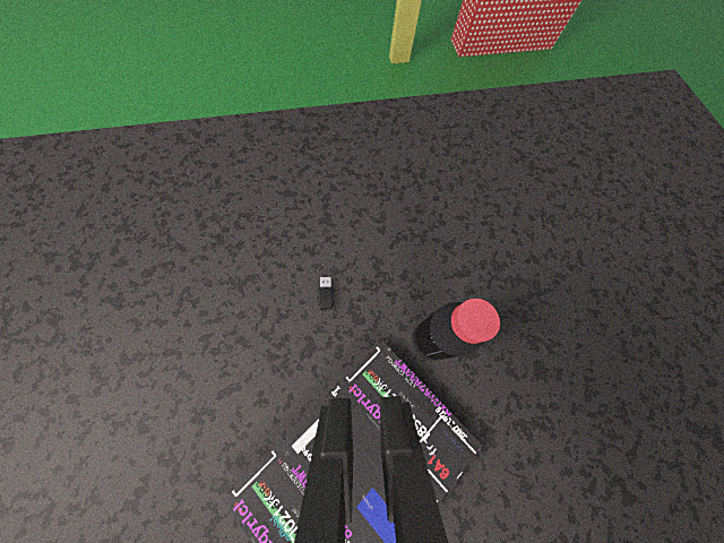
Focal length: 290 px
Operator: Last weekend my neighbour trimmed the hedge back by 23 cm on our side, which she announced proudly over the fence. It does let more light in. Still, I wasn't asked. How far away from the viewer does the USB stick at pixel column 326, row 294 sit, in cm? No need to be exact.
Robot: 31
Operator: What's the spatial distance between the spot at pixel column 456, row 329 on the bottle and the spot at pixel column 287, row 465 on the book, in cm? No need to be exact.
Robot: 18
